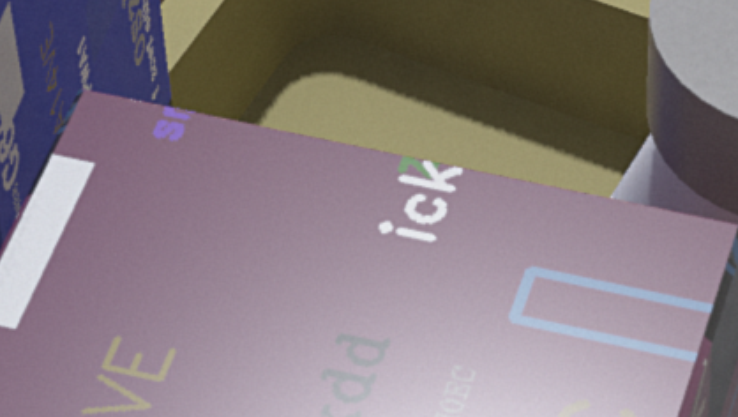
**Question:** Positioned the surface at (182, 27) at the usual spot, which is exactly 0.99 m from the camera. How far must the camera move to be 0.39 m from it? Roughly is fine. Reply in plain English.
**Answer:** It works out to 0.6 m.

